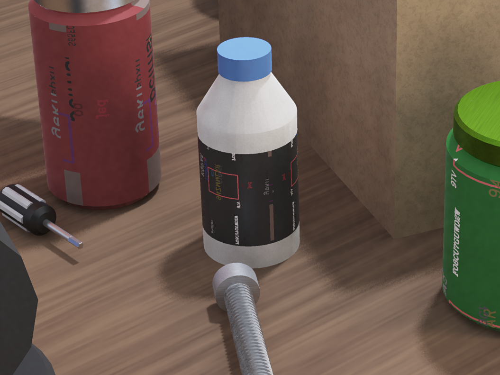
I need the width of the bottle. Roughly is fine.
6 centimeters wide.
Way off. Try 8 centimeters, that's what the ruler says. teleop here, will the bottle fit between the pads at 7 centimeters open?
nope
